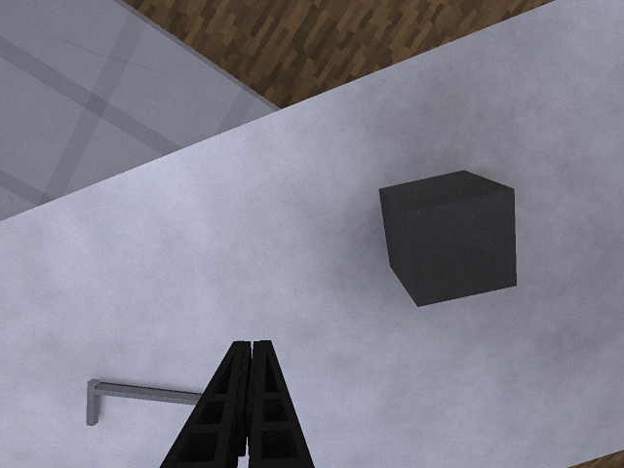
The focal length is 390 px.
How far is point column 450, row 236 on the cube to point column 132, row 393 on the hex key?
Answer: 0.194 metres
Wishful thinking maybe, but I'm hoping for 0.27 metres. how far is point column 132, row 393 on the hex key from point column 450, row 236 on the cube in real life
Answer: 0.194 metres
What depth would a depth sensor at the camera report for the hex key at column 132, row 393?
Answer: 0.22 metres
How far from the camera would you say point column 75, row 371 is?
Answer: 0.219 metres
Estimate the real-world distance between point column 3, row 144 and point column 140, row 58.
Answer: 0.078 metres
